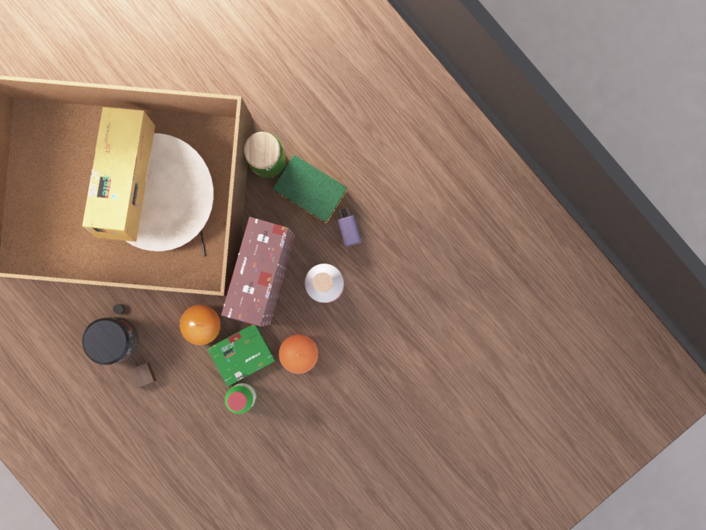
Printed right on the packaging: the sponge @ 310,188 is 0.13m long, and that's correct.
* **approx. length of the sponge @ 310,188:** 0.13m
